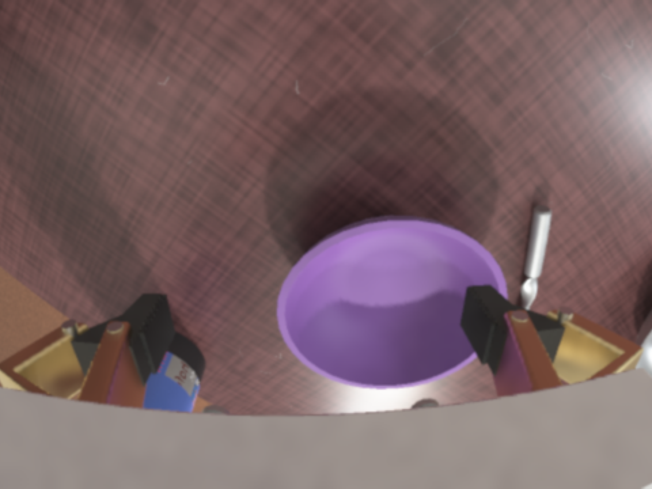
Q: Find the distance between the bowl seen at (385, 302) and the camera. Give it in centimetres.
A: 17.5
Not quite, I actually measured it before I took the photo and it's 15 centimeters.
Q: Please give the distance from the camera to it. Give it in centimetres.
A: 15
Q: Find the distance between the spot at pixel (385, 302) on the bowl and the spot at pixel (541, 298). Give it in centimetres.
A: 6.9
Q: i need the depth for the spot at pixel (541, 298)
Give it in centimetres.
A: 15
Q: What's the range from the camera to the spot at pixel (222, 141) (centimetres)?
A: 12.1
